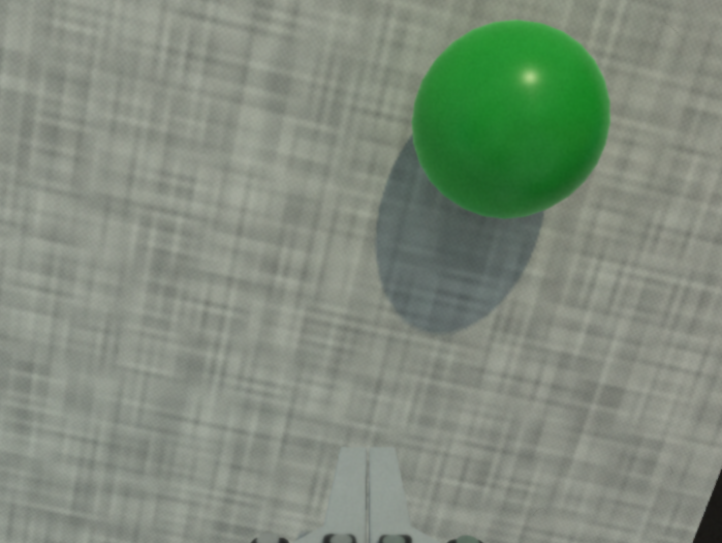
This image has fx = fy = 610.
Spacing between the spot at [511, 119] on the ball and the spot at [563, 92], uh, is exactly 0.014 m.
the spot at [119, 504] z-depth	0.227 m.
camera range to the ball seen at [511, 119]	0.147 m.
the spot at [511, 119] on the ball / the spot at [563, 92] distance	0.014 m.
